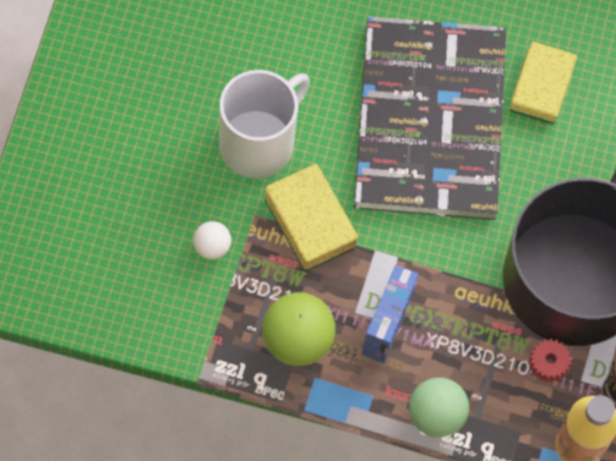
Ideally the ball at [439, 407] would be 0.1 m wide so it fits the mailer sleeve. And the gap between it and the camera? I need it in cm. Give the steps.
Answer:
Physical size ≈ 6.5 cm
Opposite edges: (409, 407), (468, 407)
Apparent size = 468 - 409 = 59 px
Focal length ≈ 2130 px
Distance = focal length * physical size / apparent size = 2130 * 6.5 / 59 = 234.7 cm
